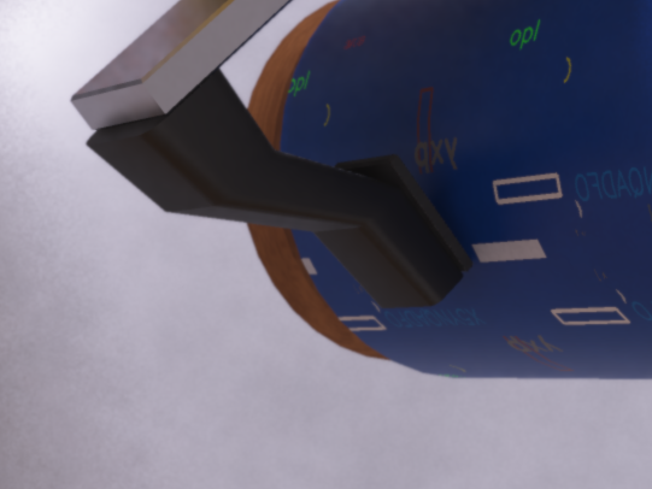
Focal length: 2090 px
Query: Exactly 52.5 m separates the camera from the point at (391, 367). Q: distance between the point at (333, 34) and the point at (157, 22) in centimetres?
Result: 4.9 centimeters
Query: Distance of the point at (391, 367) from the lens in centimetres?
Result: It looks closer to 52.5 centimeters, so I'd double-check that 52.5 m.
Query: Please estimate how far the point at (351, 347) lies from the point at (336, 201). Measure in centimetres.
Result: 7.7 centimeters
